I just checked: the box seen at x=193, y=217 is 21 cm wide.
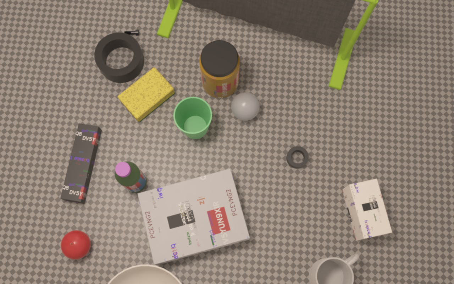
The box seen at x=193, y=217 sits 114 cm from the camera.
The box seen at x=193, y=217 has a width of 21 cm.
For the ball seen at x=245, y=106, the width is 6 cm.
